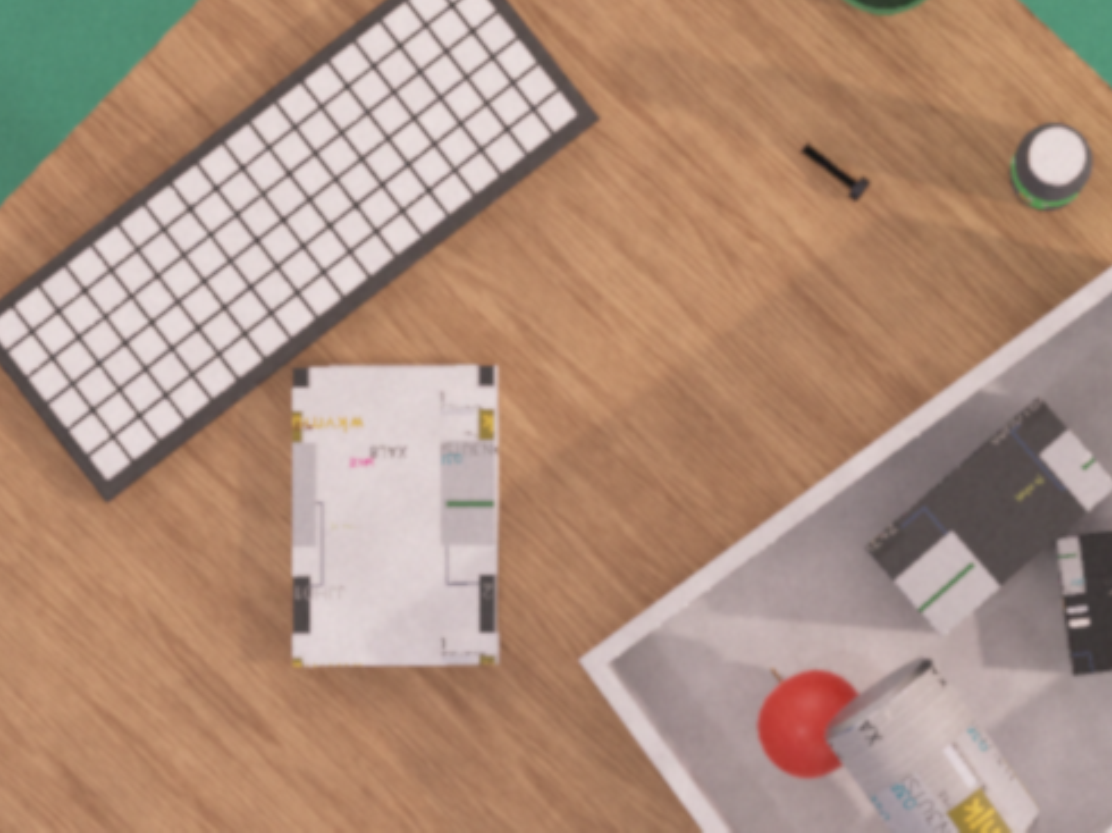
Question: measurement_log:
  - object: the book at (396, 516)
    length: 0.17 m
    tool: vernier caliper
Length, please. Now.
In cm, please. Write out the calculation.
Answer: Physical size = 17.0 cm (your figure)
So the length is 17.0 cm.
